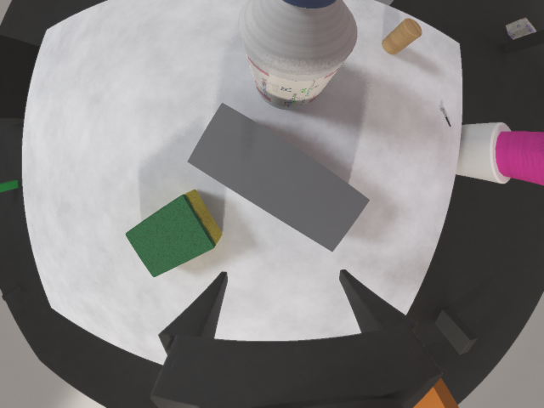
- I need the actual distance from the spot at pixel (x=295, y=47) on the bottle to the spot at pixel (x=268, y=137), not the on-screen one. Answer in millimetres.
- 72 mm
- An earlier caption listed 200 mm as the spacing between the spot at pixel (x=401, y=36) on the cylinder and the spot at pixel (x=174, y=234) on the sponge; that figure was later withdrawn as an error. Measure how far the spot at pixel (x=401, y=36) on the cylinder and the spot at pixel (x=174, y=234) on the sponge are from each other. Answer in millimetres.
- 293 mm
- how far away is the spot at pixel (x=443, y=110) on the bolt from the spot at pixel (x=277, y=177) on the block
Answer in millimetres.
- 222 mm
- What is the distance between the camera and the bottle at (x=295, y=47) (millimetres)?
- 84 mm
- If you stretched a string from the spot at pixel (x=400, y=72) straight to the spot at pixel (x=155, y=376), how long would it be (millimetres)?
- 2395 mm
